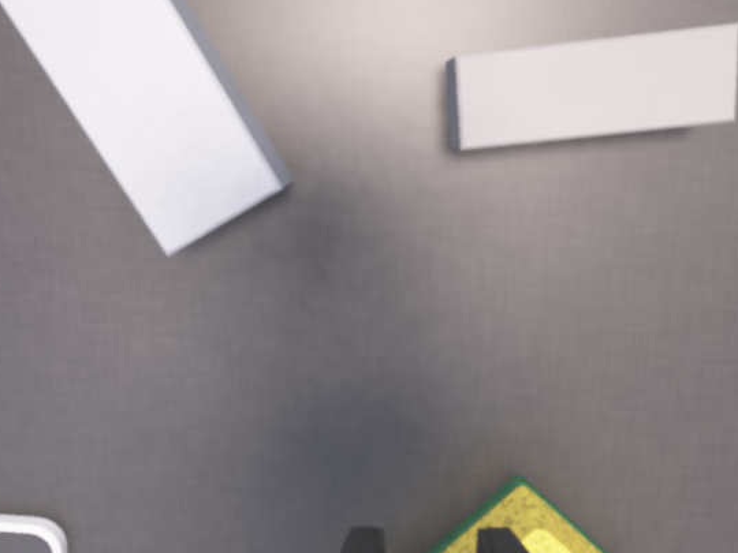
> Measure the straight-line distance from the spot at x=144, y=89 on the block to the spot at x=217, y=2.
about 4.2 centimetres
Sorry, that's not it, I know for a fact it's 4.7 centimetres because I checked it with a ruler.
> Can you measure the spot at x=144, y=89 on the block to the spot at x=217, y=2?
4.7 centimetres
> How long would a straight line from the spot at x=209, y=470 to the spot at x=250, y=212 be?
about 11.1 centimetres
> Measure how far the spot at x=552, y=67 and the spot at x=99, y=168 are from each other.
about 16.3 centimetres
